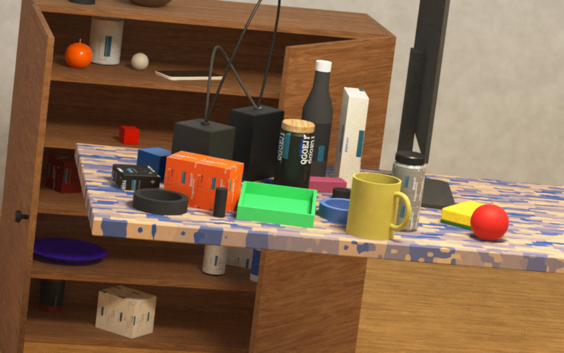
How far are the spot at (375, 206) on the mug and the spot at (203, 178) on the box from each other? Just about 0.32 m.
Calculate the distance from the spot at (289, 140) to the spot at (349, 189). ~0.15 m
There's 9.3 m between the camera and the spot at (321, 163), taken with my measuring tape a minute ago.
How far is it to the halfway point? It works out to 4.65 m.
